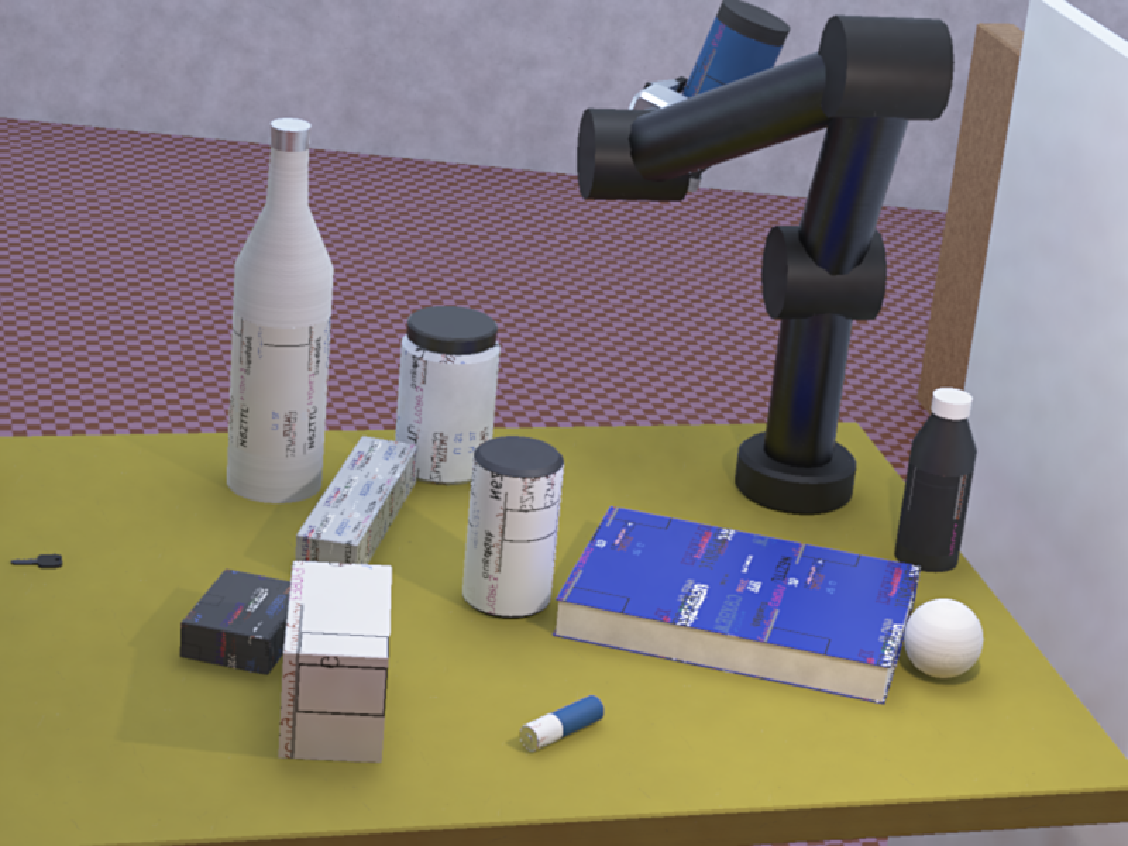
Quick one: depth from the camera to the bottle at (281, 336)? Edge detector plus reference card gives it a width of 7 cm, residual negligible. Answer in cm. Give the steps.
Actual size = 7.0 cm, as given
Edges: (233, 308), (330, 312)
Size in pixels = sqrt((330 - 233)^2 + (312 - 308)^2) = 97 px
Focal length: about 2490 px
Distance from the camera = focal length * actual size / size in pixels = 2490 * 7.0 / 97 = 179.7 cm
